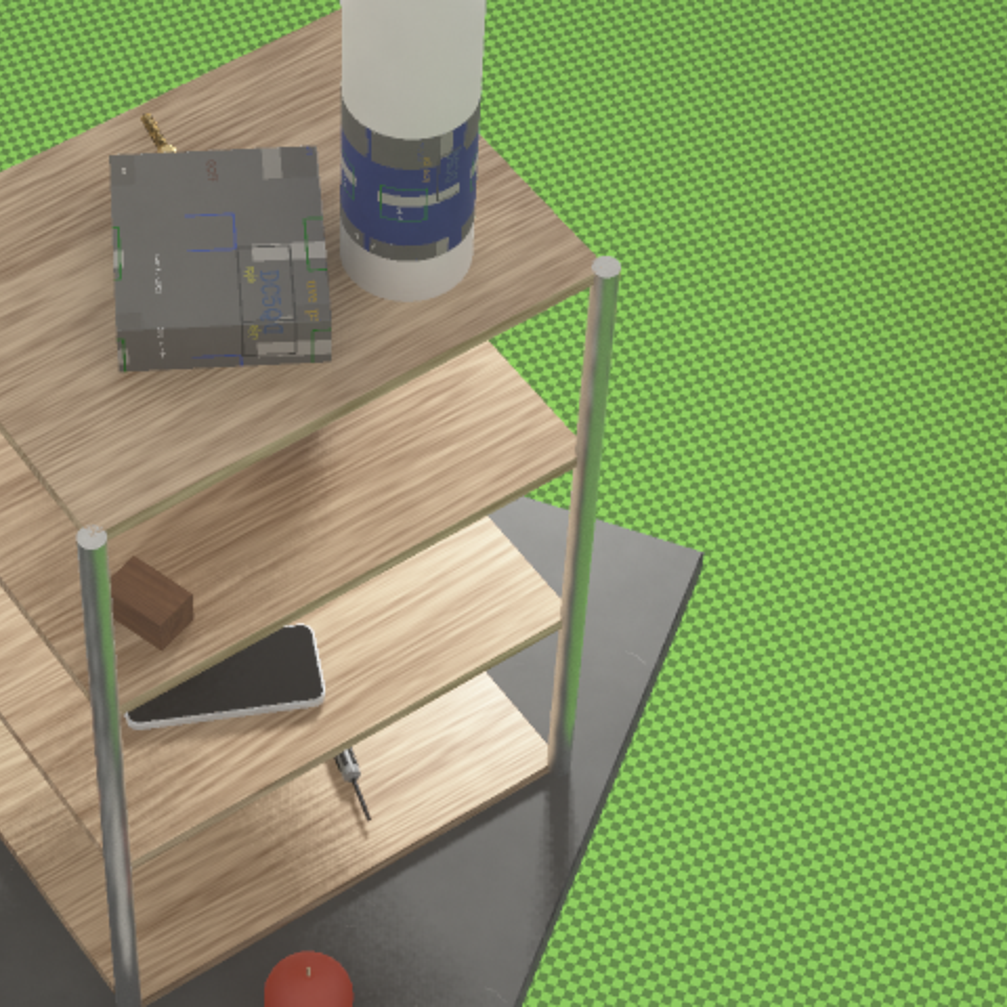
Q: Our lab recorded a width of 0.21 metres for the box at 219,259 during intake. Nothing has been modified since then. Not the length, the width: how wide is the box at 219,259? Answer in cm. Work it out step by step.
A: Physical size ≈ 21.0 cm (given)
No estimate is needed, so the answer is 21.0 cm.
